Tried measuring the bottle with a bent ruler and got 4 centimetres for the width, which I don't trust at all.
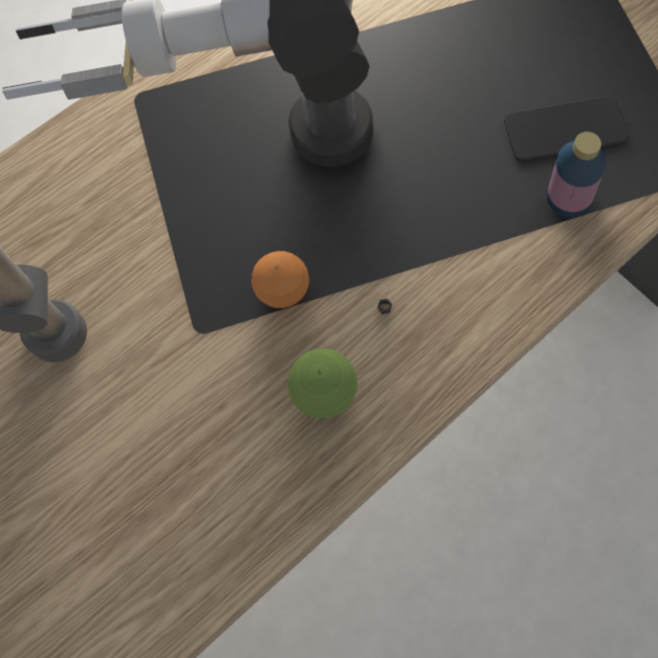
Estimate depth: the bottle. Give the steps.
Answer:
Actual span: about 5.5 cm
Edge pixels: (555, 166), (599, 182)
Apparent span = sqrt((599 - 555)^2 + (182 - 166)^2) = 47 px
Focal length: about 880 px
Distance = focal length * actual span / apparent span = 880 * 5.5 / 47 = 103.0 cm
